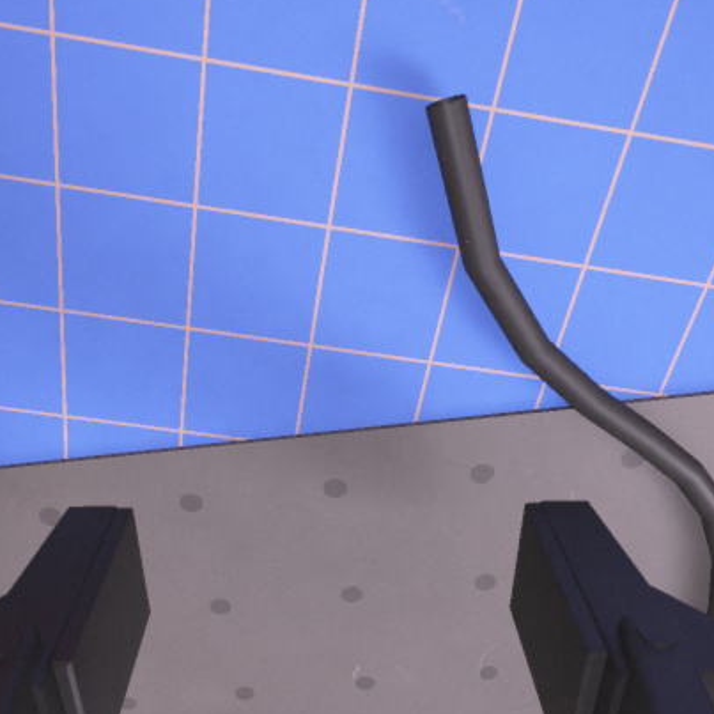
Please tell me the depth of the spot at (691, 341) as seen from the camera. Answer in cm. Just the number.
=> 11.3
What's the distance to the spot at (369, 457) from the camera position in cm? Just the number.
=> 12.1
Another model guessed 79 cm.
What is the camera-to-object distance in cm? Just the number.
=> 12.1
